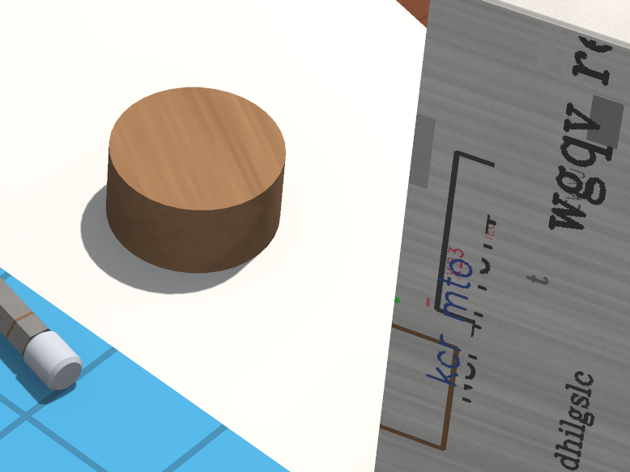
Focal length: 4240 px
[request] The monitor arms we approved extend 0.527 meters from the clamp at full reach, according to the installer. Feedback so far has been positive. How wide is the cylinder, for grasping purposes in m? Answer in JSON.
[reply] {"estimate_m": 0.042}
